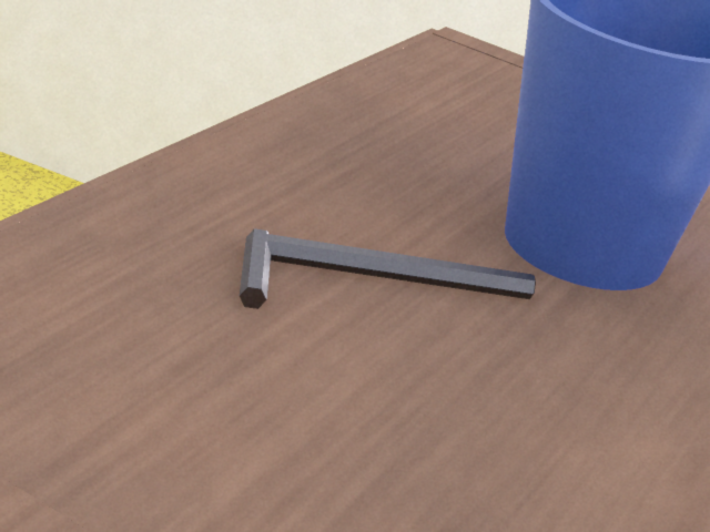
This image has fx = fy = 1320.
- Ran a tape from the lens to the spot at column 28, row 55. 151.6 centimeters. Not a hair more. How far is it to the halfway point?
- It works out to 75.8 centimeters.
